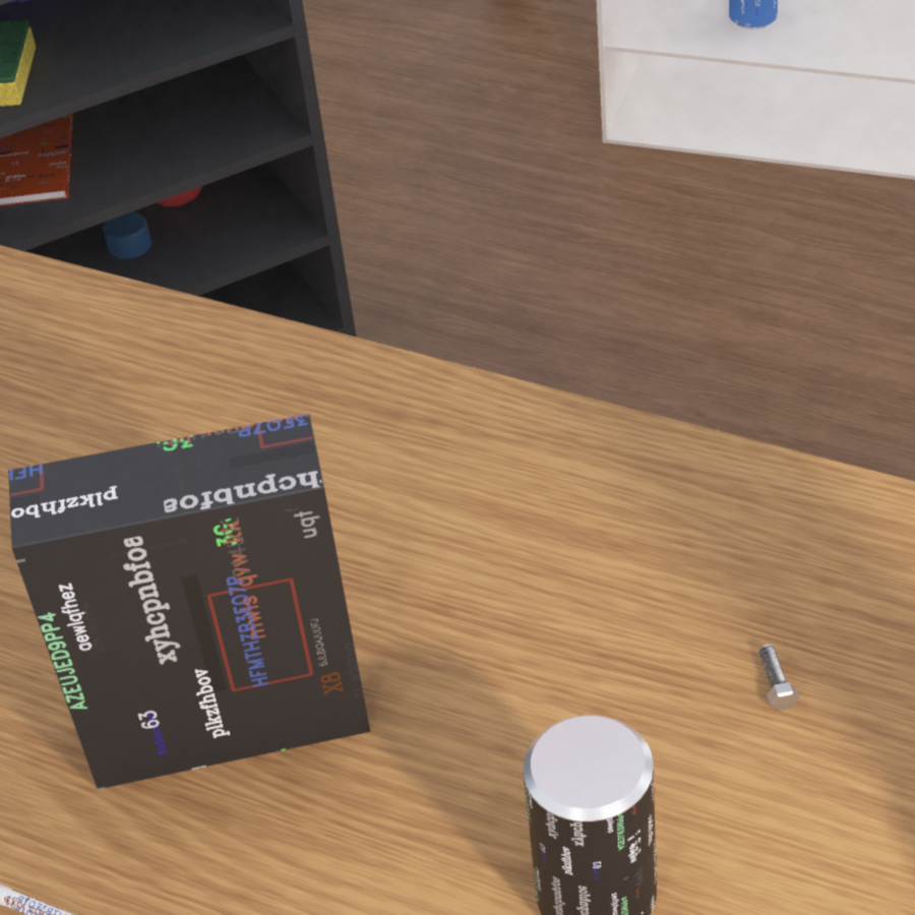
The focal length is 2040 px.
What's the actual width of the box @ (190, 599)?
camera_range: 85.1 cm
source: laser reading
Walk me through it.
Distance from the camera ≈ 85.1 cm (as stated)
Edge pixels: (42, 631), (340, 575)
Apparent span = √((340 − 42)² + (631 − 575)²) = 303 px
True span = distance from the camera × apparent span / focal length = 85.1 × 303 / 2040 = 12.6 cm
